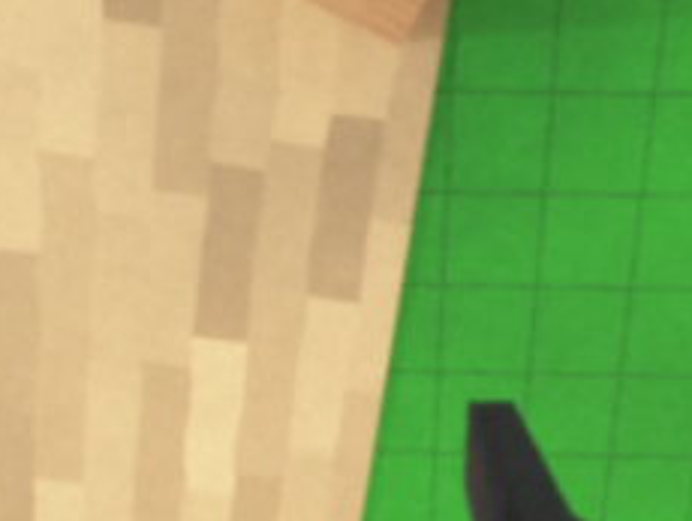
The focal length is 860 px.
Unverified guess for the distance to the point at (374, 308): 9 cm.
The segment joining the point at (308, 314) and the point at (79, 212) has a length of 6 cm.
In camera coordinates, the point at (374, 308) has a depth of 21 cm.
